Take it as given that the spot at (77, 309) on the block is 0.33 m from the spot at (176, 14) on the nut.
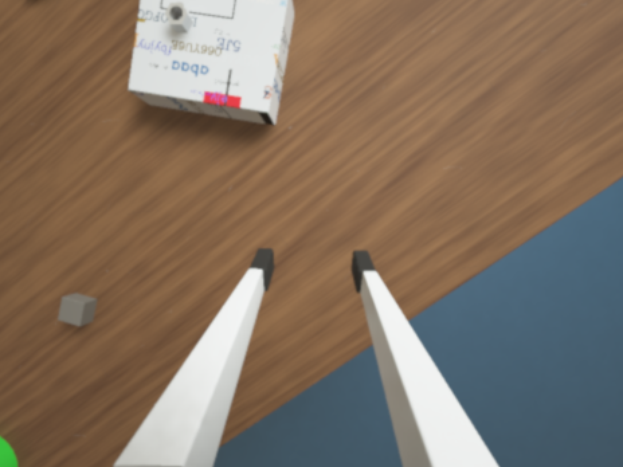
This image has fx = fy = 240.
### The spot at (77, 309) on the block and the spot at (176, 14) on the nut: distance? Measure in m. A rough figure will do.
0.33 m

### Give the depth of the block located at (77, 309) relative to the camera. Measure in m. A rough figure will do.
0.28 m

